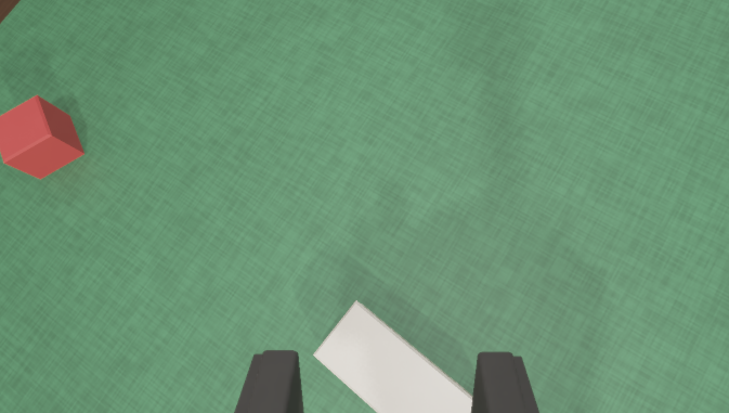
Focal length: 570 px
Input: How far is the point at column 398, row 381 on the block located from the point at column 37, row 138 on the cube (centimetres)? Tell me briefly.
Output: roughly 20.2 centimeters
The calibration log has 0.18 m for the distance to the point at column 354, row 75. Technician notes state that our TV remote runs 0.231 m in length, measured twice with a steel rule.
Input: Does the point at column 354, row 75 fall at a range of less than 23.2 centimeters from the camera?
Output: Yes.
